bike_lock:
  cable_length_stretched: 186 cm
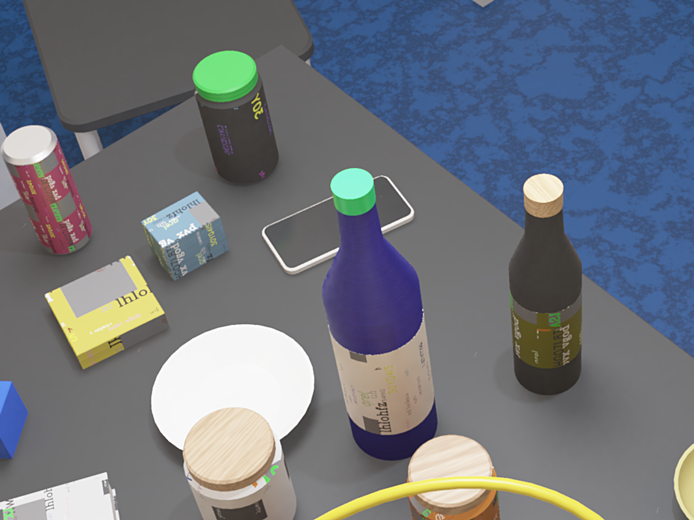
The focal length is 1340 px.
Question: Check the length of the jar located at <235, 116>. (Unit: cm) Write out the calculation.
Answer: Depth ≈ 135.2 cm
Edge pixels: (219, 52), (251, 181)
Span in pixels = √((251 − 219)² + (181 − 52)²) = 133 px
True span = depth × span in pixels ÷ focal length = 135.2 × 133 ÷ 1340 = 13.4 cm
